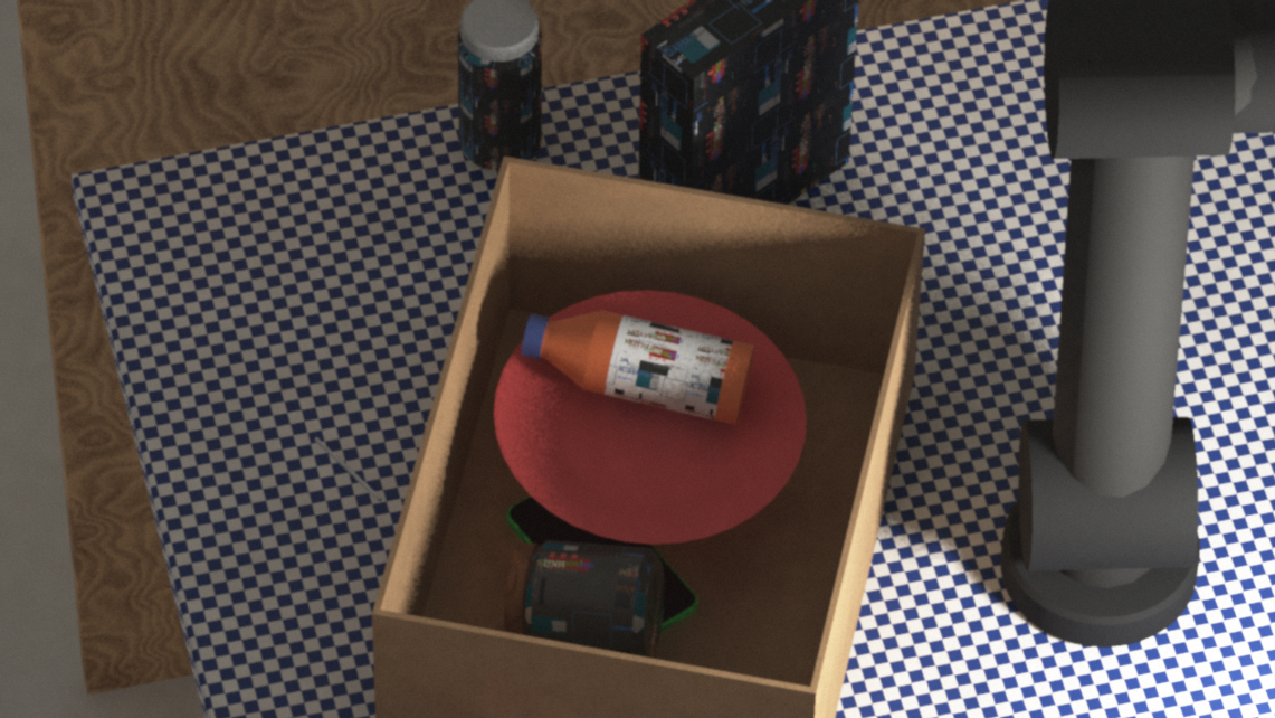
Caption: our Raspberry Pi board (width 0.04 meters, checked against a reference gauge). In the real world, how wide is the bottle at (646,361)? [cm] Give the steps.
Depth ≈ 450.4 cm
Edges: (626, 398), (645, 320)
Size in pixels = √((645 − 626)² + (398 − 320)²) = 80 px
Focal length ≈ 6510 px
Actual size = depth × size in pixels ÷ focal length = 450.4 × 80 ÷ 6510 = 5.5 cm
